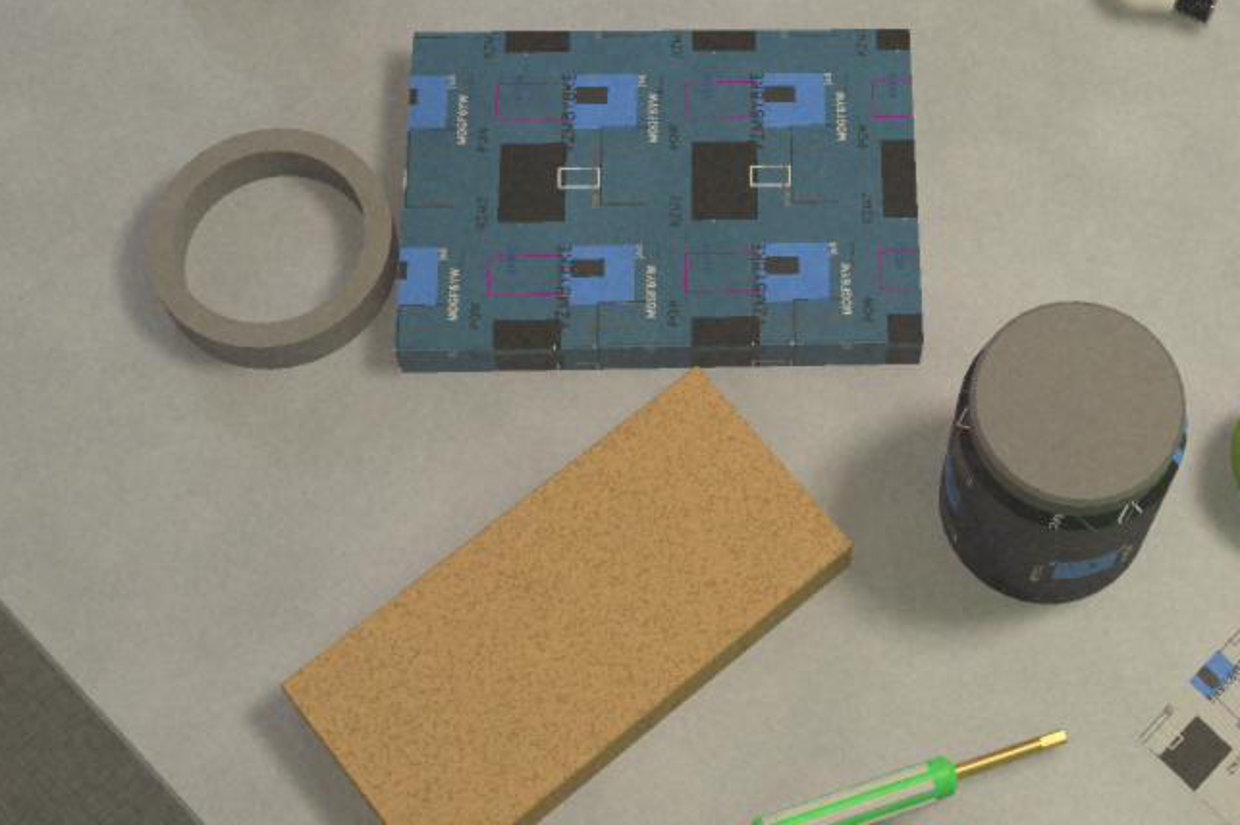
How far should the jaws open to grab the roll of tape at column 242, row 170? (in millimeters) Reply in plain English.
Around 96 mm across.

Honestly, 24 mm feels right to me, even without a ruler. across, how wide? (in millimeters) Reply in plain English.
Around 96 mm across.

